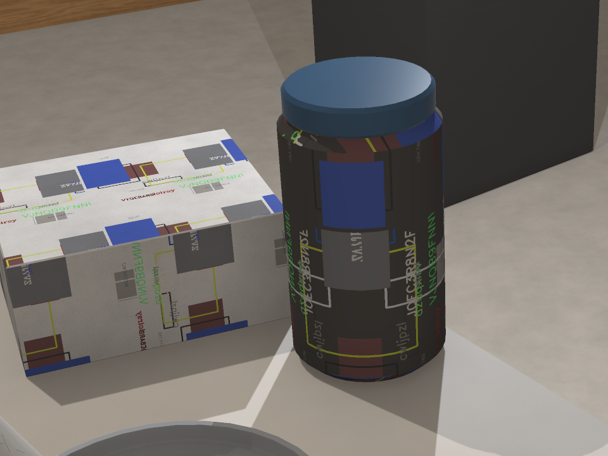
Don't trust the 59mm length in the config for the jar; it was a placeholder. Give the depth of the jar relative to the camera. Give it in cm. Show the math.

Physical size ≈ 16.2 cm
Opposite edges: (357, 57), (369, 381)
Size in the image = √((369 − 357)² + (381 − 57)²) = 324 px
Focal length ≈ 1290 px
Depth = focal length × physical size ÷ size in the image = 1290 × 16.2 ÷ 324 = 64.5 cm
